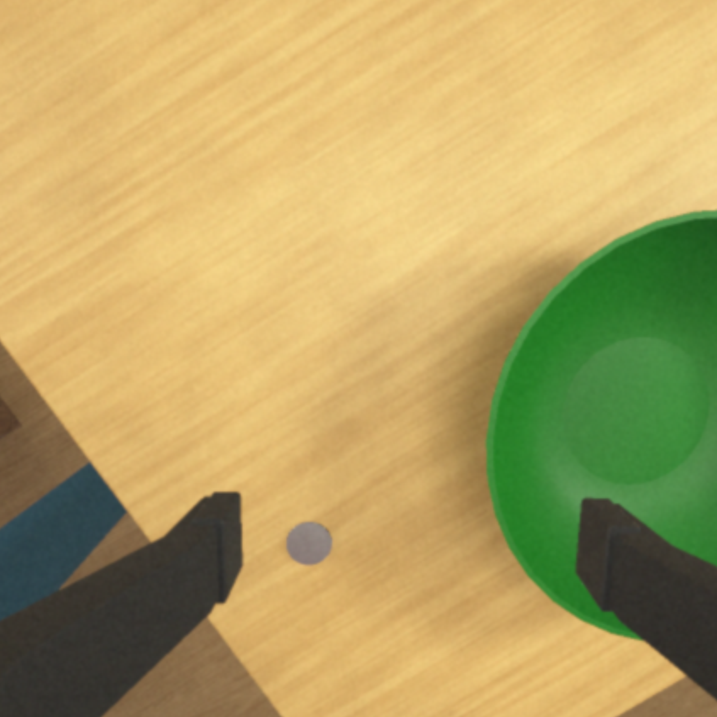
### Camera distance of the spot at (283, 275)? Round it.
Approx. 0.28m.

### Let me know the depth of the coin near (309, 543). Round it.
Approx. 0.29m.

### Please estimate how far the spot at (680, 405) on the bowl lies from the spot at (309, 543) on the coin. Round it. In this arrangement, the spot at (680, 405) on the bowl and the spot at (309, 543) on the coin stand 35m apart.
I think there's been a mix-up: it looks like 0.21m, not 35m.

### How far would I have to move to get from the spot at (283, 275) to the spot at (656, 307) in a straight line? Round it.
Approx. 0.19m.

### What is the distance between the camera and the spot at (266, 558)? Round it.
Approx. 0.3m.

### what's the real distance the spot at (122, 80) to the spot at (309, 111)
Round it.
Approx. 0.08m.

